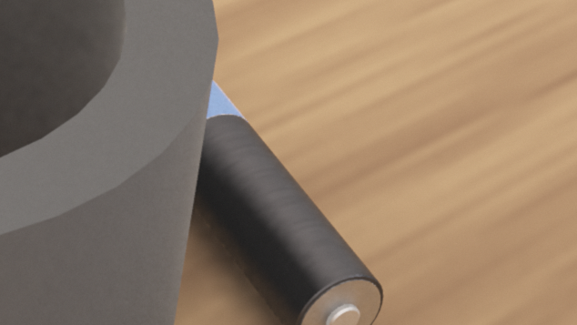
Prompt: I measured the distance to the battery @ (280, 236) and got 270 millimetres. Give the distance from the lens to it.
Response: 270 millimetres

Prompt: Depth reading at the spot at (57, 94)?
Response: roughly 276 millimetres

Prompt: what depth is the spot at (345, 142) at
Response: roughly 312 millimetres

